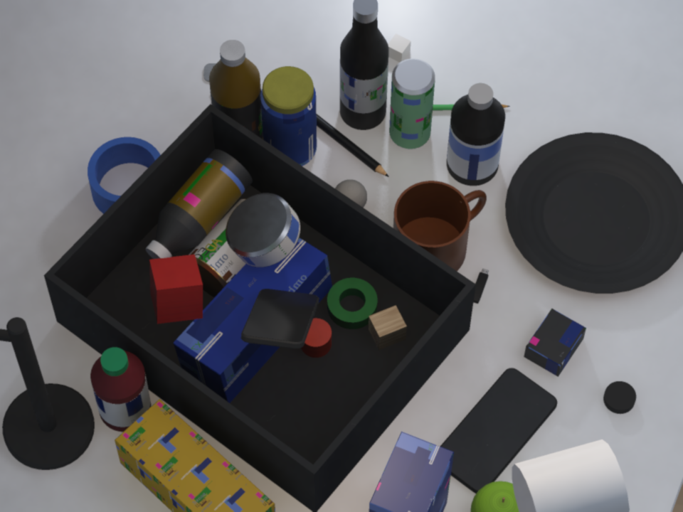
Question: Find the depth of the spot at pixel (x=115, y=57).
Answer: Approximately 2.56 m.

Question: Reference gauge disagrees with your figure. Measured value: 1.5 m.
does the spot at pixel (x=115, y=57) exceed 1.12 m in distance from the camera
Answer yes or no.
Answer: Yes.

